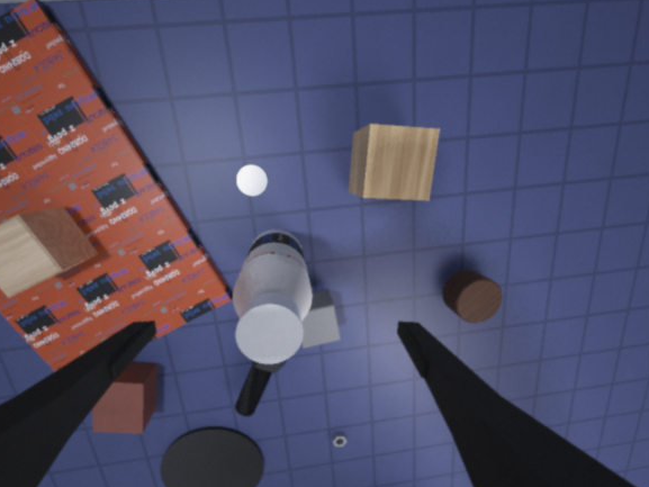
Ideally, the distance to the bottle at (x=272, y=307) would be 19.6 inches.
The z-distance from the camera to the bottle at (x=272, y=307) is 5 inches.
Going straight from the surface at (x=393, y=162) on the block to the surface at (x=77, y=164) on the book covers 8.9 inches.
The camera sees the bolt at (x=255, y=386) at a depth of 10 inches.
